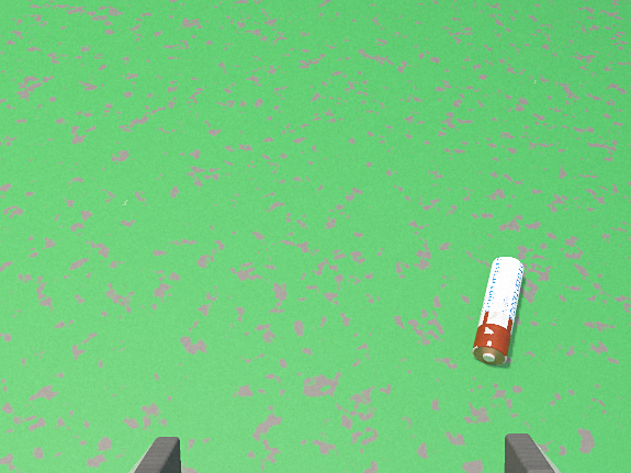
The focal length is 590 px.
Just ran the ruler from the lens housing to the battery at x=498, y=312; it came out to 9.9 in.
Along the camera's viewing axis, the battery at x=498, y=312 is 9.9 in out.
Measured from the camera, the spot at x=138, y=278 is 10.7 in away.
